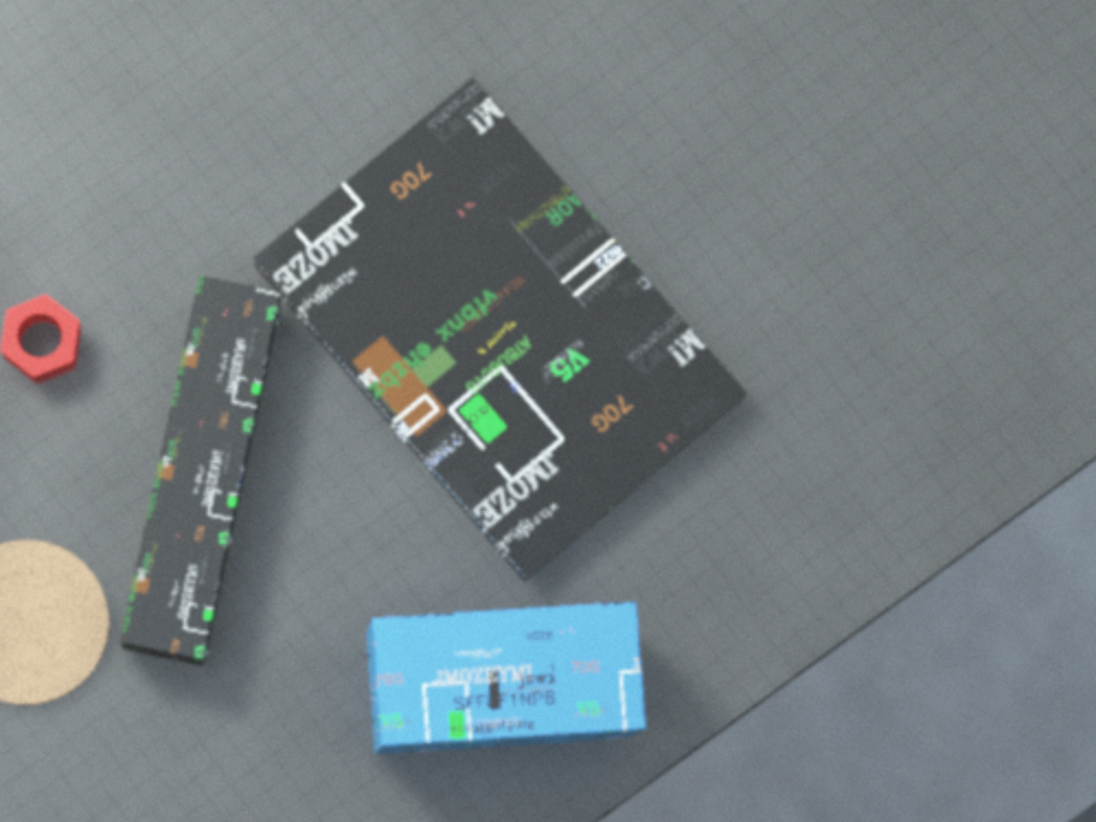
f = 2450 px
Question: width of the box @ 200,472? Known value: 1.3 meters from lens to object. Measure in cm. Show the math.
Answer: Distance = 130.0 cm, as given
Endpoints: (160, 462), (242, 479)
Apparent span = √((242 − 160)² + (479 − 462)²) = 84 px
Actual span = distance × apparent span / focal length = 130.0 × 84 / 2450 = 4.5 cm
